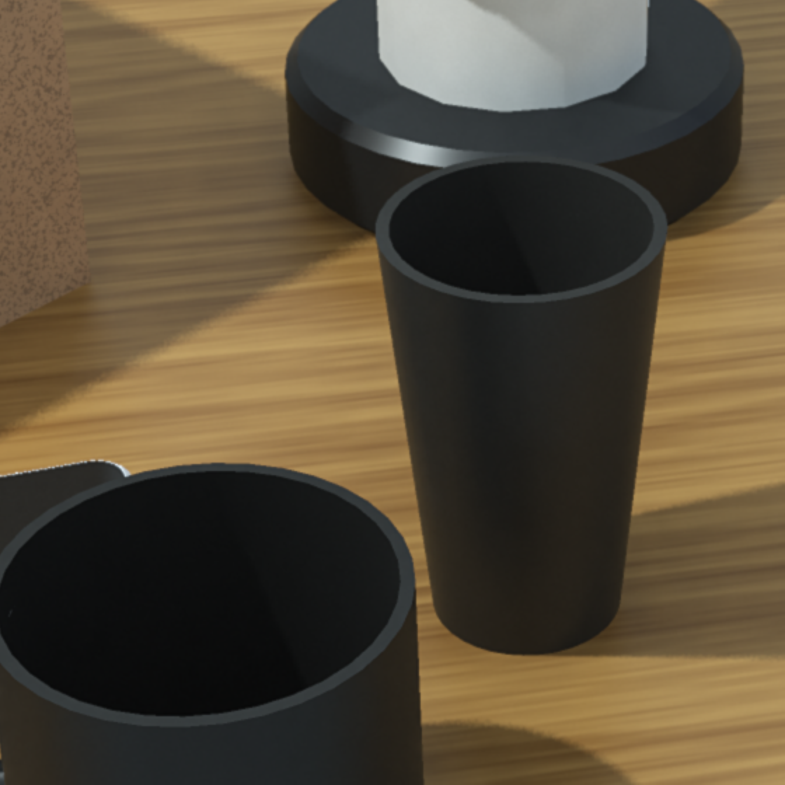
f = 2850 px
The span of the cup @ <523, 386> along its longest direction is 4.6 in.
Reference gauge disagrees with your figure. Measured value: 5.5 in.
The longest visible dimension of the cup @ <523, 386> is 5.5 in.
